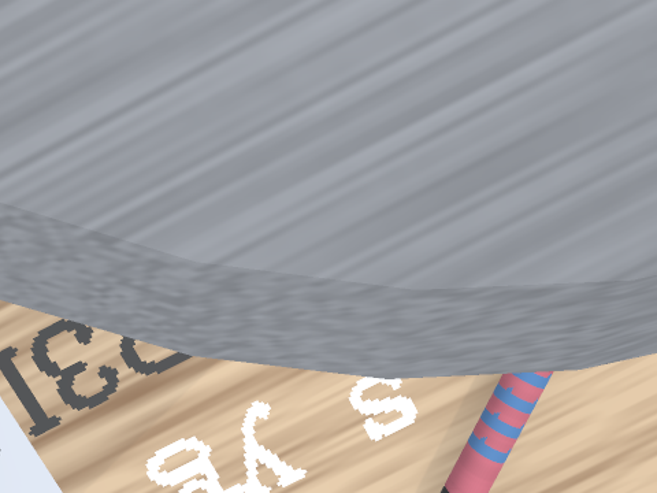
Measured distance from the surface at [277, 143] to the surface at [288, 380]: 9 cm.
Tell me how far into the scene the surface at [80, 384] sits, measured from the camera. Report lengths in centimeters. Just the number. 9.9
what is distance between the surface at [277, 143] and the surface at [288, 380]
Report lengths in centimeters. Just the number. 9
